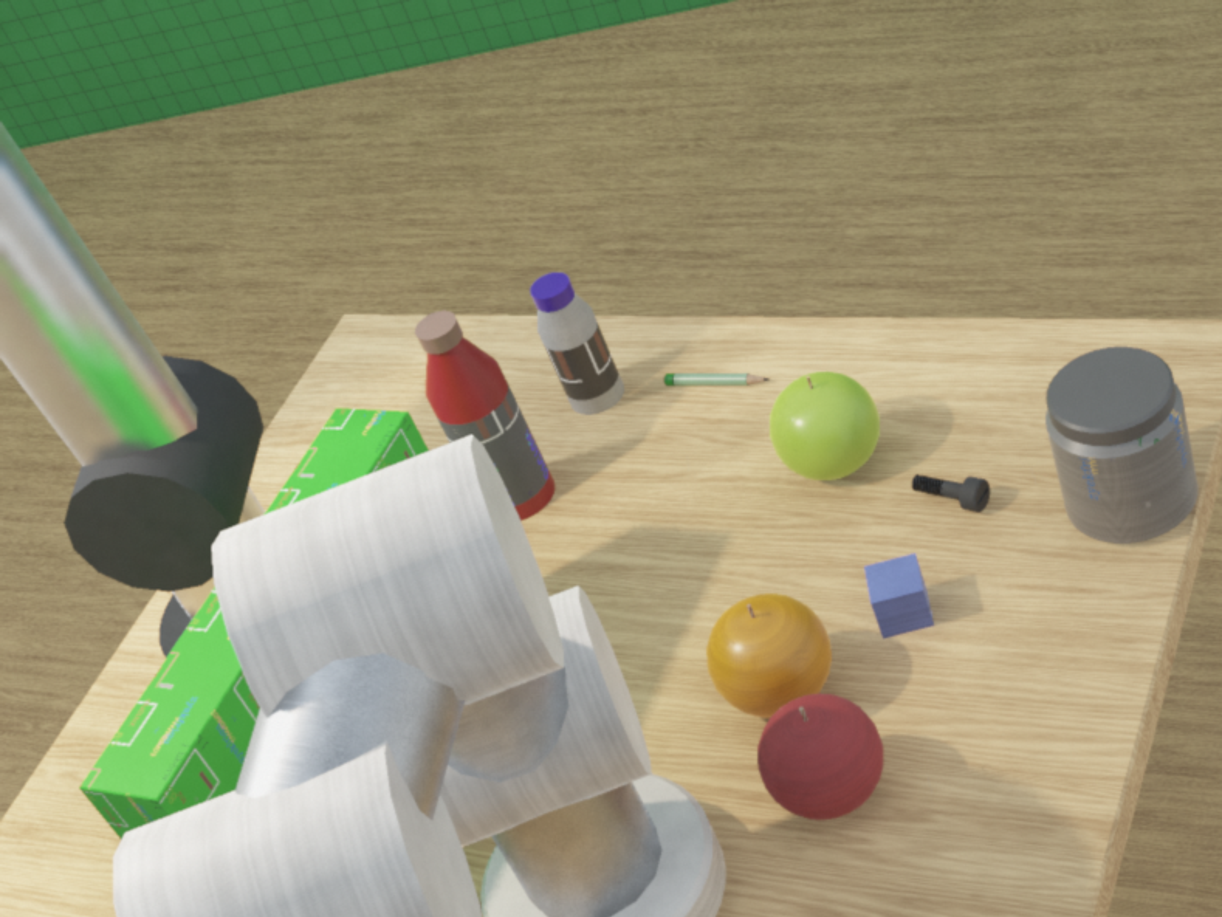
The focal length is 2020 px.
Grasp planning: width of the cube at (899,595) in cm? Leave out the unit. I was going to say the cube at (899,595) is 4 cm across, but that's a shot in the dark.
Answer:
3
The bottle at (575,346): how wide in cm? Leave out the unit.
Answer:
4
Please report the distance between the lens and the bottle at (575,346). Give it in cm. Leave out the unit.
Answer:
149
